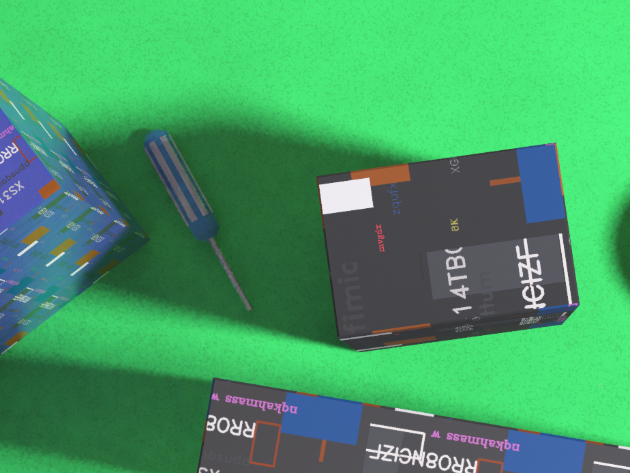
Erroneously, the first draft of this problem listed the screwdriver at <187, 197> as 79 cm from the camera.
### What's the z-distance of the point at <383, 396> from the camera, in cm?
roughly 97 cm

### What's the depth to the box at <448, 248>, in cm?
roughly 81 cm

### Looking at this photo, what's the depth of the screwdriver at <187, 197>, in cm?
roughly 97 cm

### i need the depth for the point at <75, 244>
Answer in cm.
roughly 88 cm

